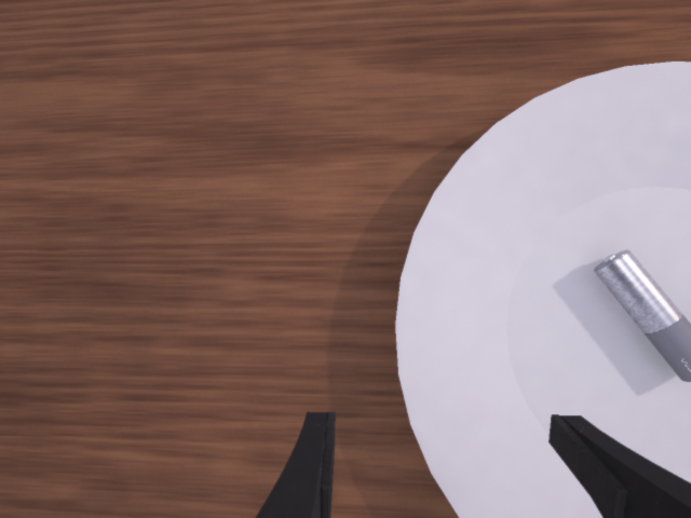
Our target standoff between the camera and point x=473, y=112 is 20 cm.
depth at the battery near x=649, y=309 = 15.5 cm
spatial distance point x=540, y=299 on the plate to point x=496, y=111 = 8.3 cm
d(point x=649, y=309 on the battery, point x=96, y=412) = 22.7 cm
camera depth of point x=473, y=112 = 18.9 cm
